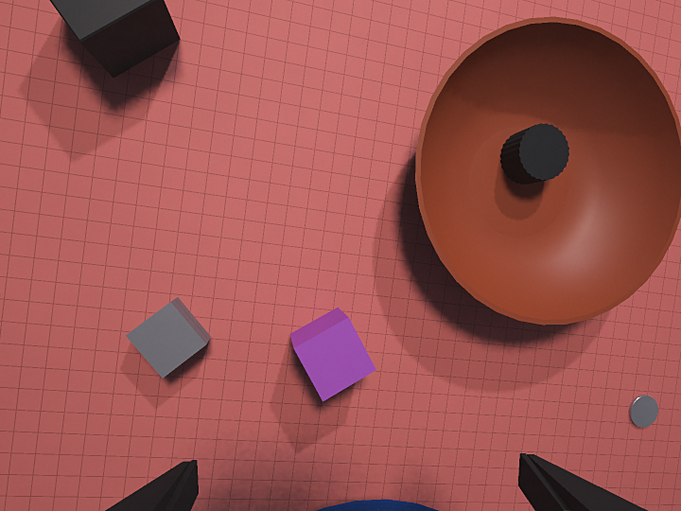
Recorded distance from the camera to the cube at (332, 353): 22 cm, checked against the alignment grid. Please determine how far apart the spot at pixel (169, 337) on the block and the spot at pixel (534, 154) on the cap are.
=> I get 24 cm.
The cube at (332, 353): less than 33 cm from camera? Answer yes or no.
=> Yes
